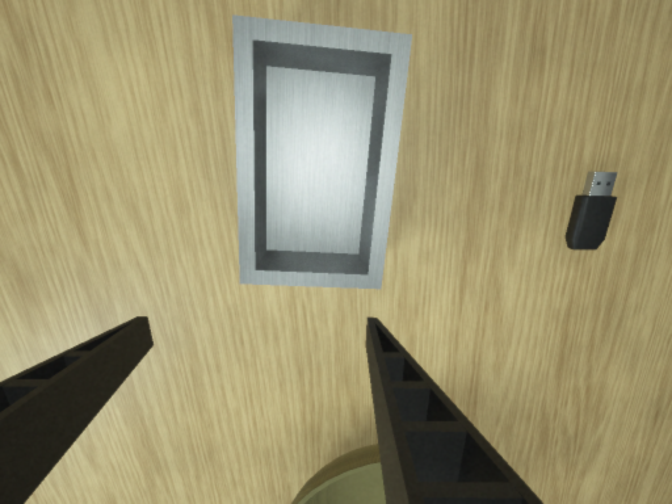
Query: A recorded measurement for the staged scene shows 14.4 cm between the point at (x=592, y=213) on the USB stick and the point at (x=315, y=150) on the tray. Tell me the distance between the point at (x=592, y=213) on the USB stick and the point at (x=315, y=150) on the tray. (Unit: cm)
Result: 14.4 cm.
